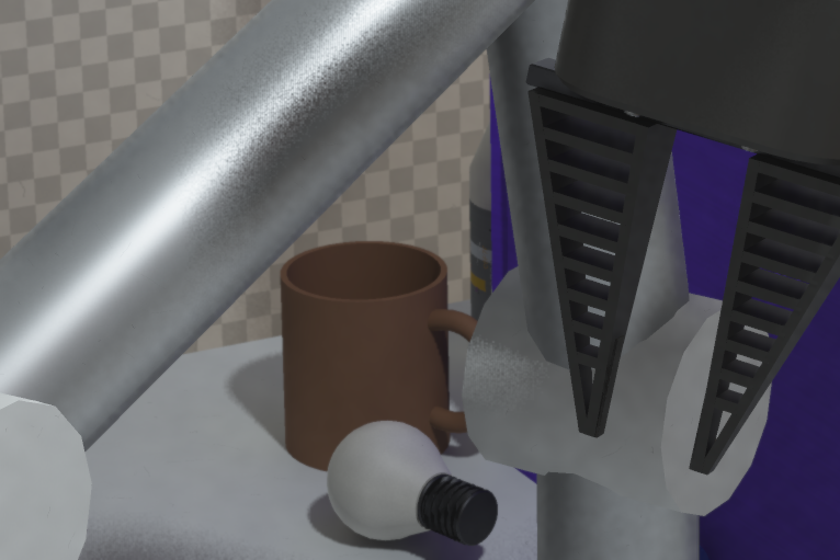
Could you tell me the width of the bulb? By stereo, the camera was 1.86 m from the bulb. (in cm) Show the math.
Depth = 186.0 cm (given)
Edge pixels: (409, 535), (416, 428)
Apparent size = √((416 - 409)² + (535 - 428)²) = 107 px
Focal length ≈ 3620 px
Actual size = depth × apparent size / focal length = 186.0 × 107 / 3620 = 5.5 cm
